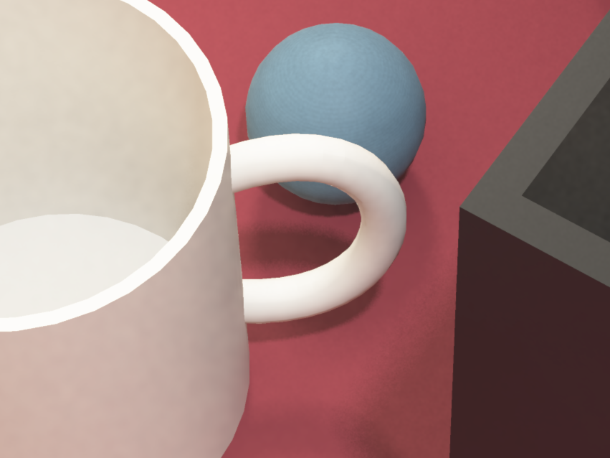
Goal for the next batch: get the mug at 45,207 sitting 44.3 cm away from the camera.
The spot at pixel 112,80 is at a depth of 55.3 cm.
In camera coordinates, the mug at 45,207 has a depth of 60.1 cm.
